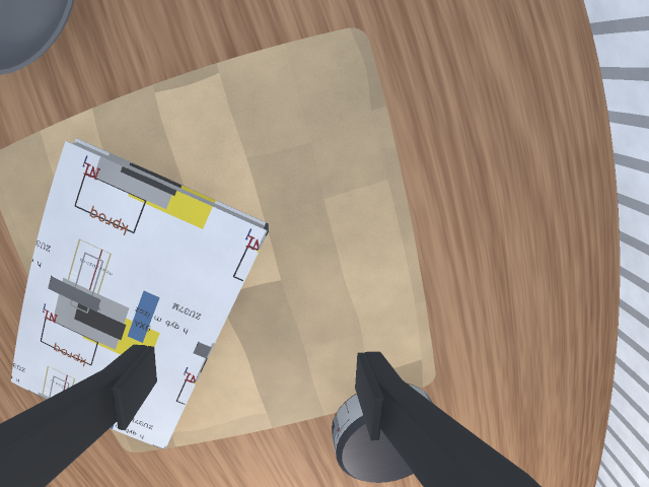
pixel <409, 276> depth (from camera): 29.8 cm
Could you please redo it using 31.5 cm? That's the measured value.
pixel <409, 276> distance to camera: 31.5 cm
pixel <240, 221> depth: 26.9 cm
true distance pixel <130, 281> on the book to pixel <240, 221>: 8.6 cm
